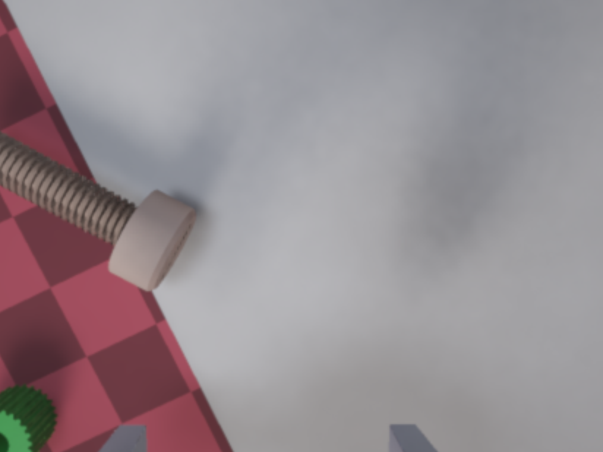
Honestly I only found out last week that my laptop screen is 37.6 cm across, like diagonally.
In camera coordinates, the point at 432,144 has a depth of 20.2 cm.
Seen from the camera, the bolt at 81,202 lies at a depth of 16.2 cm.
